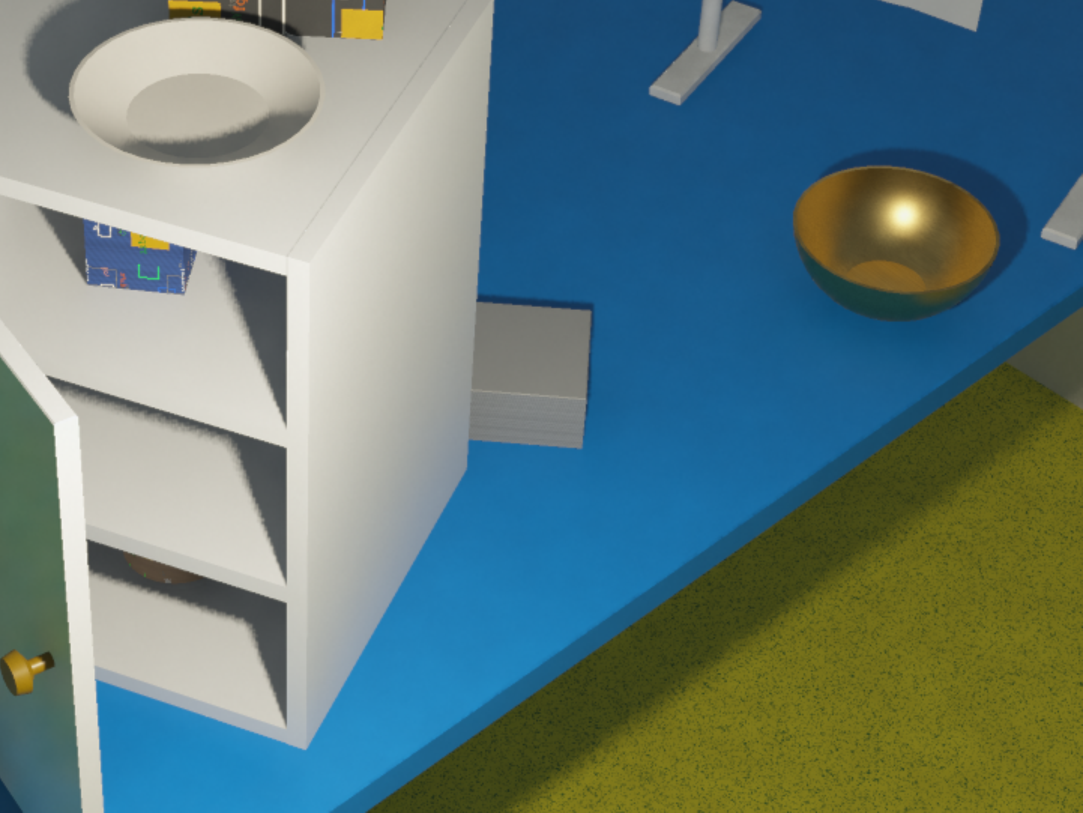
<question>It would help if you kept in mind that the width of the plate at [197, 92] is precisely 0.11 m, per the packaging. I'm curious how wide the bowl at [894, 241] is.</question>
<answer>0.11 m</answer>
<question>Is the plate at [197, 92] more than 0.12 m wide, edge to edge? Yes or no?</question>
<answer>no</answer>
